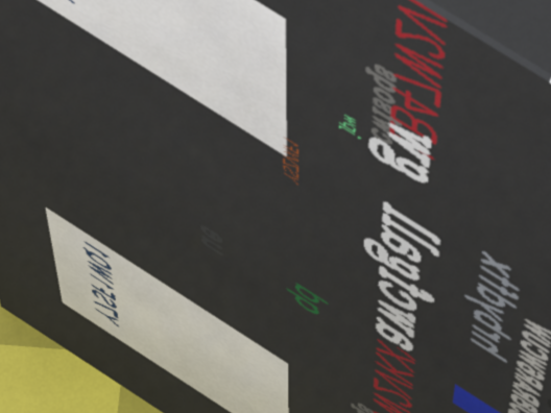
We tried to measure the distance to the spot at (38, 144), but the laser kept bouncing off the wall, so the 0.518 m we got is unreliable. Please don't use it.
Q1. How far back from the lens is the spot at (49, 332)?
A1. 0.758 m.

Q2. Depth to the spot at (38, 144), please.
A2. 0.651 m.

